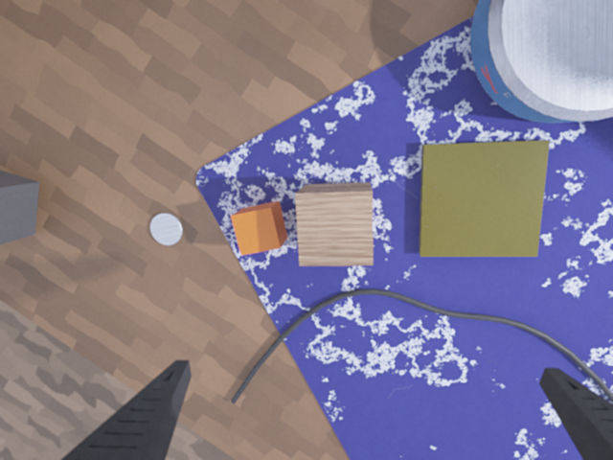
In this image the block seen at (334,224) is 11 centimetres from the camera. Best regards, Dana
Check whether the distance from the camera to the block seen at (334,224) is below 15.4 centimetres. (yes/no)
yes
